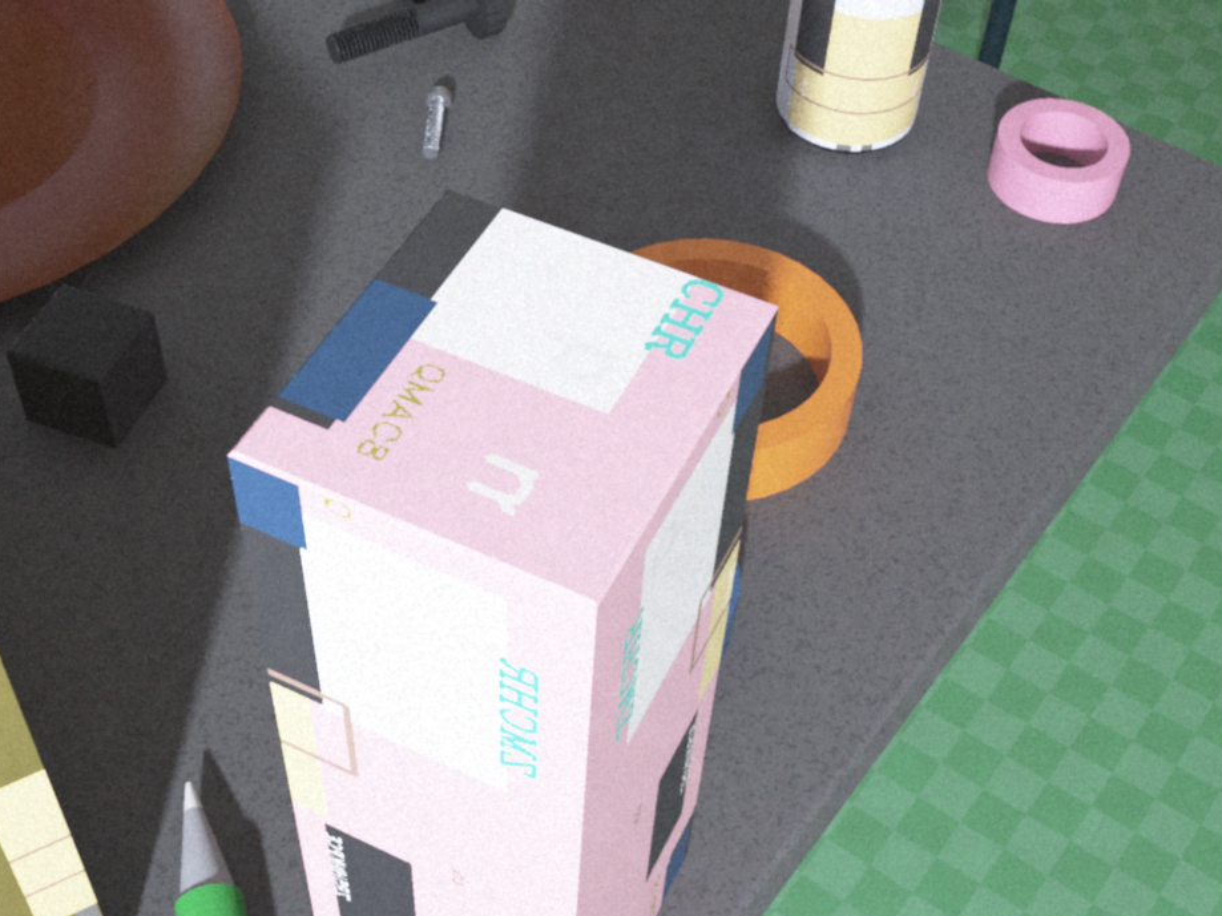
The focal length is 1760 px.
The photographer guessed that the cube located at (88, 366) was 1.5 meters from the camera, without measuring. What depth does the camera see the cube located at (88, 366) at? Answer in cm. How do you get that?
Real span ≈ 4.9 cm
Edges: (15, 342), (160, 389)
Span in pixels = √((160 − 15)² + (389 − 342)²) = 152 px
Depth = focal length × real span ÷ span in pixels = 1760 × 4.9 ÷ 152 = 56.7 cm
